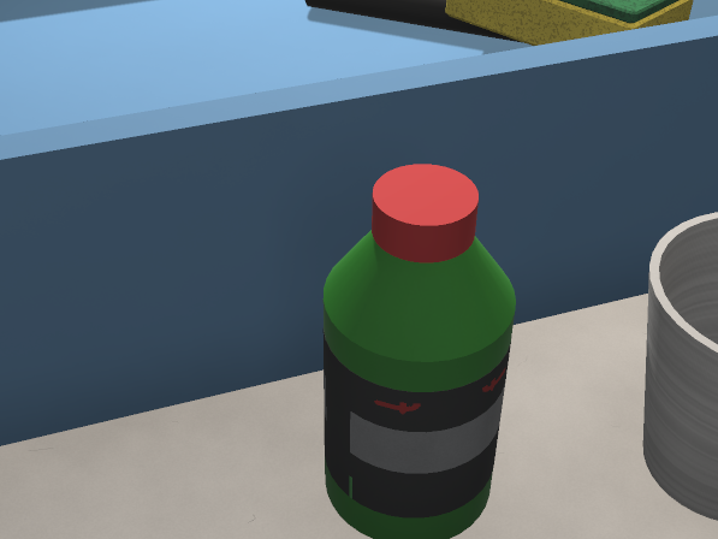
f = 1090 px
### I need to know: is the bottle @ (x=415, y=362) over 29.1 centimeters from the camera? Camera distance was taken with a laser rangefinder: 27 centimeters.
no

